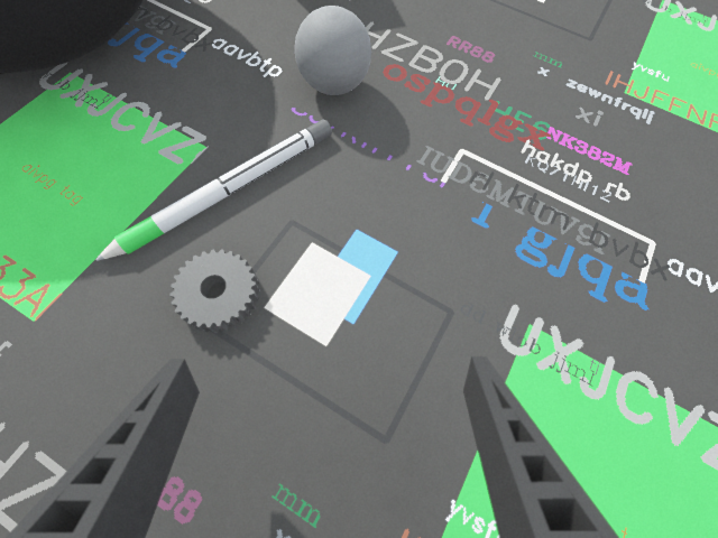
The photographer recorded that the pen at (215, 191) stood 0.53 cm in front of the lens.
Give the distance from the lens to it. That 0.53 cm doesn't fit this picture. I'd estimate 16.8 cm.
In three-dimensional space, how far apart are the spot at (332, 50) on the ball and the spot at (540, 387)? around 17.6 cm
